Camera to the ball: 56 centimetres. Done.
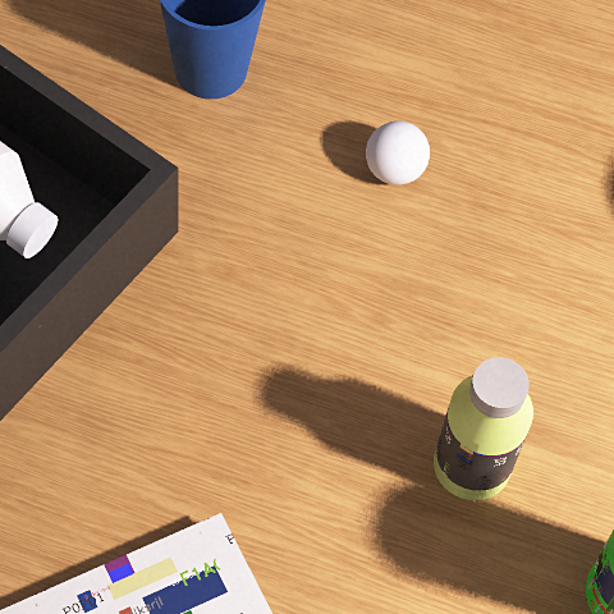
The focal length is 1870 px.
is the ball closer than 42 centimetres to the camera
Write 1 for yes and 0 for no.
0

